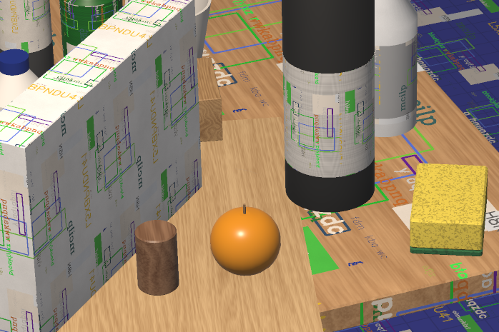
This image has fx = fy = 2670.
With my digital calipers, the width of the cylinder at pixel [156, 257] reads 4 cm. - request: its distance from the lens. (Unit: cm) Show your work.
Real size = 4.0 cm, as given
Edges: (136, 258), (177, 256)
Apparent size = √((177 − 136)² + (258 − 256)²) = 41 px
Distance from the camera = focal length × real size ÷ apparent size = 2670 × 4.0 ÷ 41 = 260.5 cm
